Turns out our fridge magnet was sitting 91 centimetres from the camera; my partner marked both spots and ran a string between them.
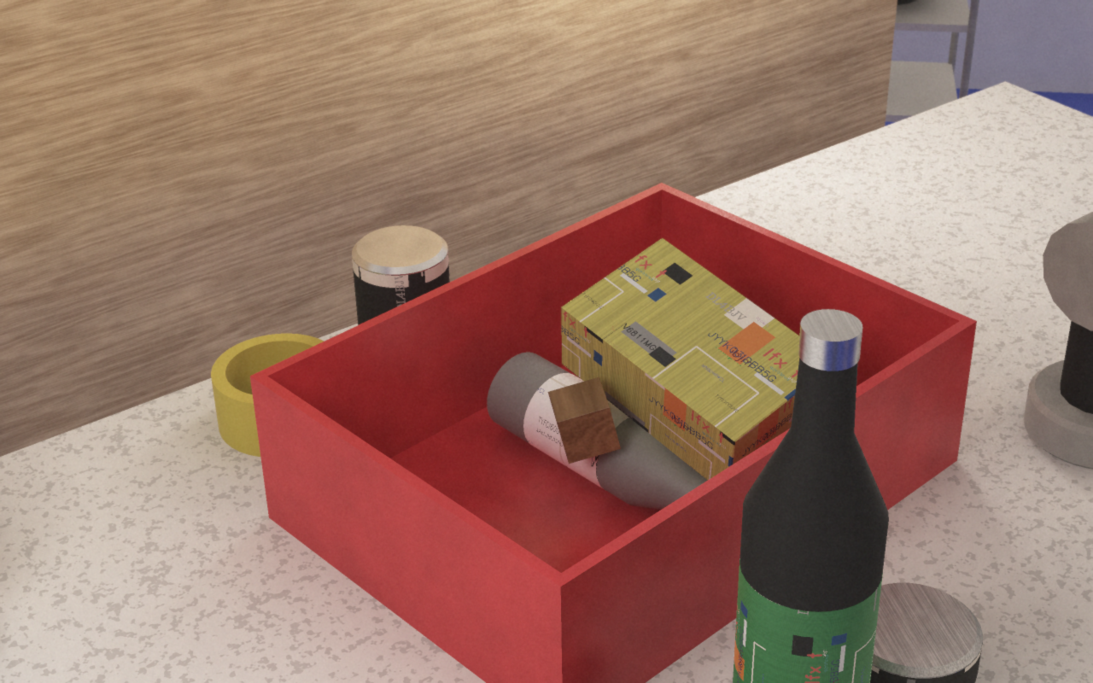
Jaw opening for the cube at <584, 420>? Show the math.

Depth ~ 112.3 cm
Endpoints: (559, 427), (610, 412)
Apparent span = sqrt((610 - 559)**2 + (427 - 412)**2) = 53 px
Focal length ~ 1680 px
Real span = depth * apparent span / focal length = 112.3 * 53 / 1680 = 3.5 cm
